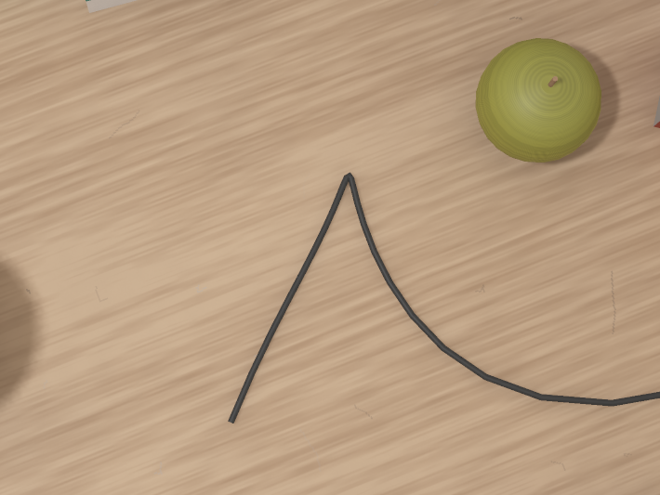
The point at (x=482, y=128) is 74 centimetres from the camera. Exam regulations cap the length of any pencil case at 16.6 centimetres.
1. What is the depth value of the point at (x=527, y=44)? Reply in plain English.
Depth: 72.7 centimetres.
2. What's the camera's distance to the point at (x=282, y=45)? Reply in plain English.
It's 76.7 centimetres away.
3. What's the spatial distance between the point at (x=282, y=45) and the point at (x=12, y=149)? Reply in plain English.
It comes to 15.2 centimetres.
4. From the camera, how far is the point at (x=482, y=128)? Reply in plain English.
No need to estimate: it's 74 centimetres.
